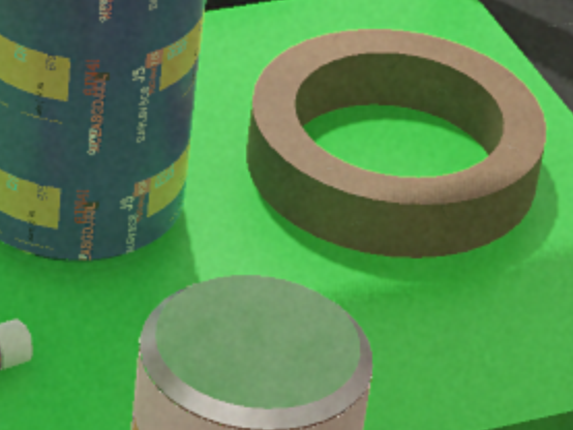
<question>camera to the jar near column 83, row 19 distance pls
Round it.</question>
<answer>38 inches.</answer>
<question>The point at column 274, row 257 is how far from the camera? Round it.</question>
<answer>41 inches.</answer>
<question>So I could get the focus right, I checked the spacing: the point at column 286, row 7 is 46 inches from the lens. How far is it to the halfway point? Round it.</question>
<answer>23 inches.</answer>
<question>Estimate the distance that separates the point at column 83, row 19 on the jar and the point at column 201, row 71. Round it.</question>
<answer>7 inches.</answer>
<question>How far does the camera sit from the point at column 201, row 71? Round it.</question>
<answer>44 inches.</answer>
